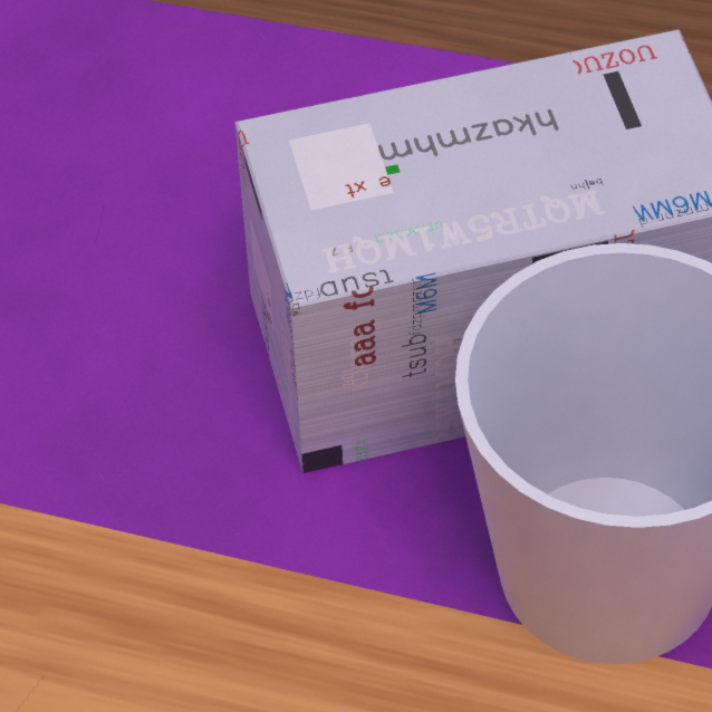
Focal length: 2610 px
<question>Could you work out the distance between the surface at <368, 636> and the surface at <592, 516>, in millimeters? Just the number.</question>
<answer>104</answer>
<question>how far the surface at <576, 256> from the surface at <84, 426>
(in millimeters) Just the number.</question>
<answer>160</answer>
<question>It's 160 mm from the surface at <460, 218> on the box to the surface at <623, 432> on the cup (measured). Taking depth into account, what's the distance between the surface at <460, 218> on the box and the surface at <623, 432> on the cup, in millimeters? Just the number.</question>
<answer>160</answer>
